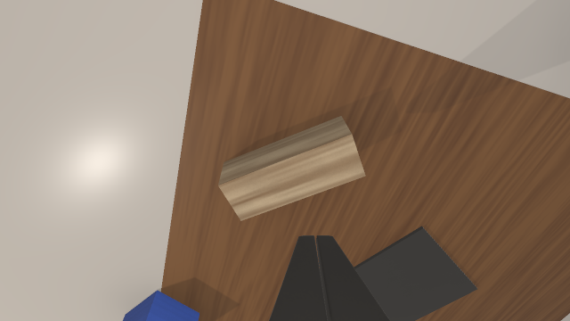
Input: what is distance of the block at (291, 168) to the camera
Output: 15.5 cm
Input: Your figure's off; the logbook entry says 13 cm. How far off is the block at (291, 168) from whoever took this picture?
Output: 13 cm
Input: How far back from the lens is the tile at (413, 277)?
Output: 19.8 cm
